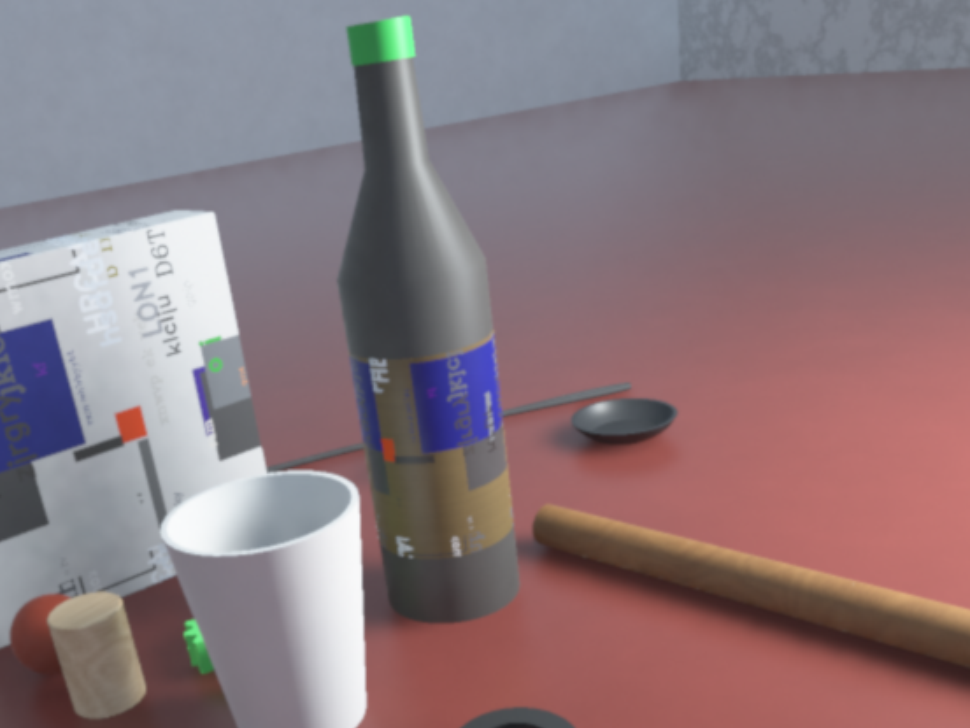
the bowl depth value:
81.3 cm
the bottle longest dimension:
30.1 cm
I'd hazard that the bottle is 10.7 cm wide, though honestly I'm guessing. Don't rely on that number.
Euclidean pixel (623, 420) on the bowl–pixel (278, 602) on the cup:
44.4 cm
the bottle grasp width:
7.3 cm
